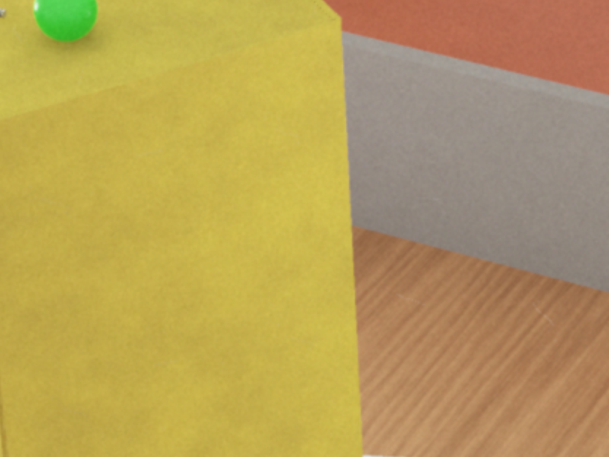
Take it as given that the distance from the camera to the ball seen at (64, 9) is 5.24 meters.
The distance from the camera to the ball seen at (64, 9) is 5.24 meters.
